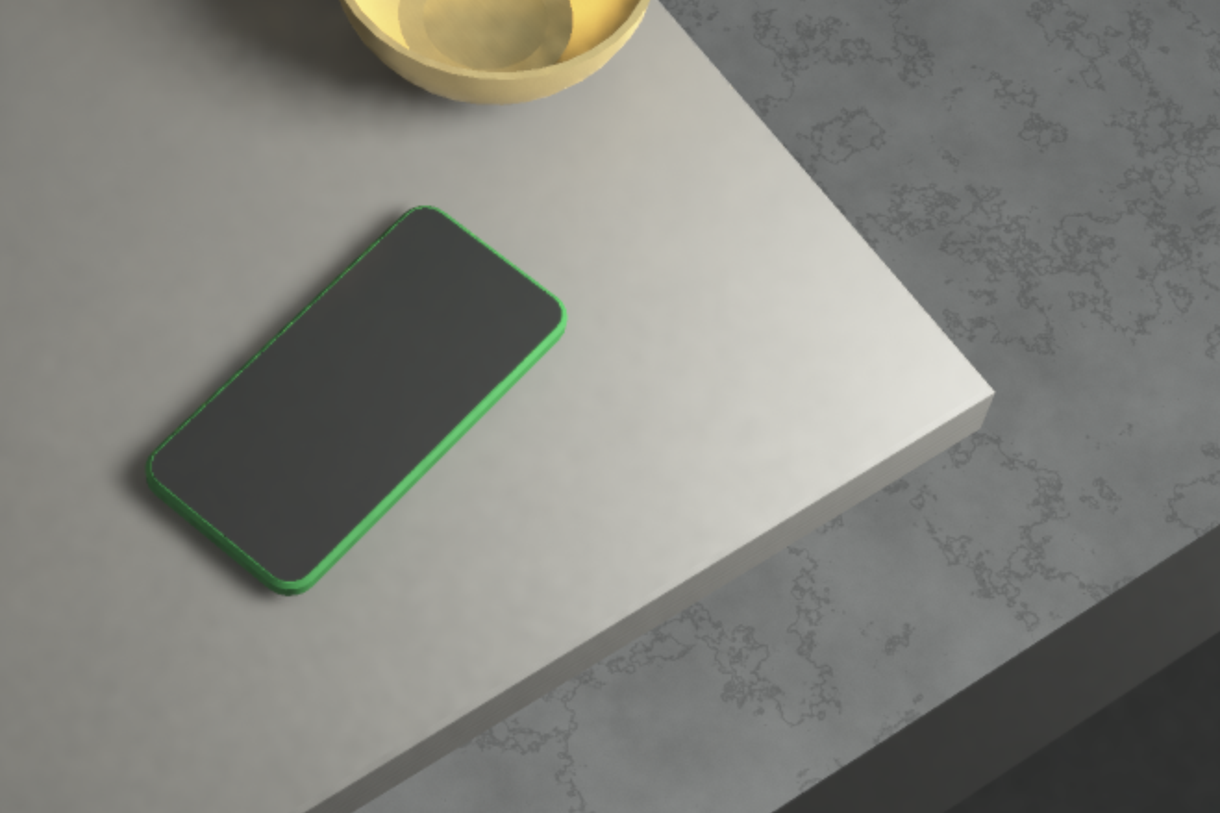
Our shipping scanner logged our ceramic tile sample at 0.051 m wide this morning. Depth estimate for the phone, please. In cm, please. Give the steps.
Physical span: about 7.2 cm
Edge pixels: (285, 325), (429, 469)
Span in the image = sqrt((429 - 285)^2 + (469 - 325)^2) = 204 px
Focal length: about 3270 px
Depth = focal length * physical span / span in the image = 3270 * 7.2 / 204 = 115.4 cm
